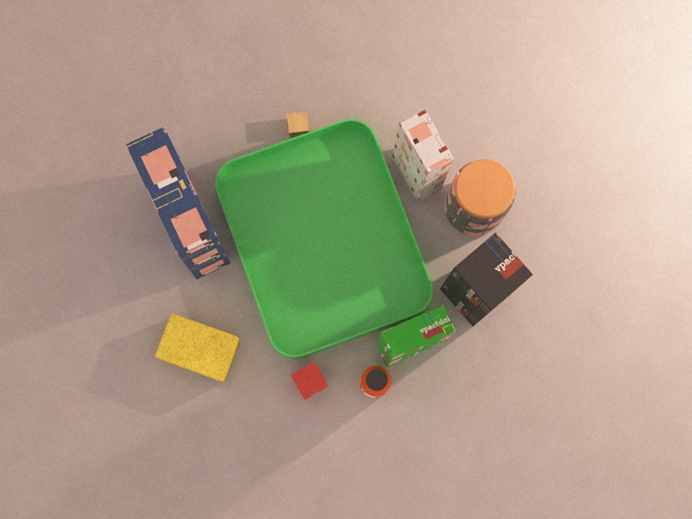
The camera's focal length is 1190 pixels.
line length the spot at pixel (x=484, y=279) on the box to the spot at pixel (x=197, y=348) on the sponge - 0.43 metres
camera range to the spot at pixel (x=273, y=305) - 1.73 metres
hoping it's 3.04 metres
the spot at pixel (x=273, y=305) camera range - 1.73 metres
